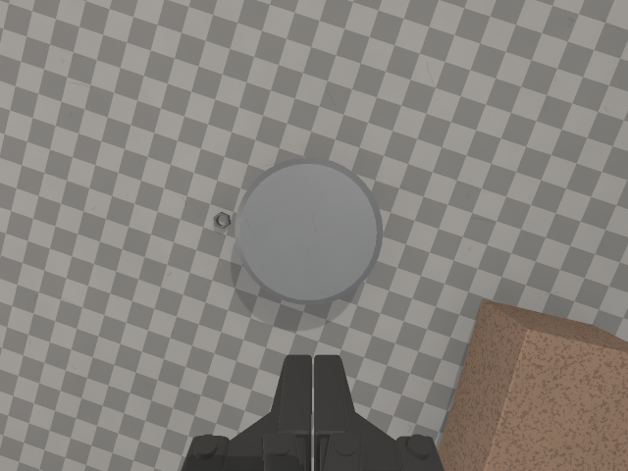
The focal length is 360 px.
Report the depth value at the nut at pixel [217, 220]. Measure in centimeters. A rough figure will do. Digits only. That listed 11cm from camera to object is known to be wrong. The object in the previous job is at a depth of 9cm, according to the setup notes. 24
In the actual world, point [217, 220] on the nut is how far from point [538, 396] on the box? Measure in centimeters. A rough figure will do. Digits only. 21
